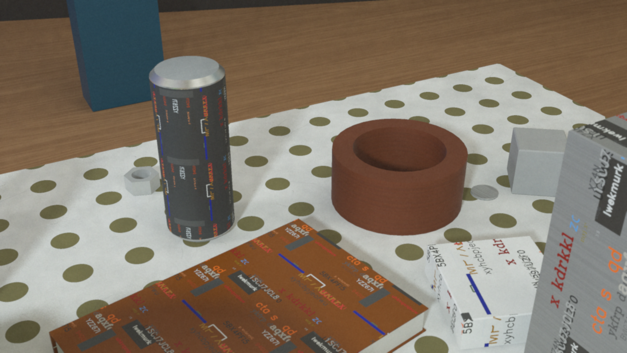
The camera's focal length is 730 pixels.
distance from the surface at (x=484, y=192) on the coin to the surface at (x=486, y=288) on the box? Approx. 160 mm.
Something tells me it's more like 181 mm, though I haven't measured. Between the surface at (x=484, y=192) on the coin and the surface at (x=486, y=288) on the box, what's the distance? Approx. 160 mm.
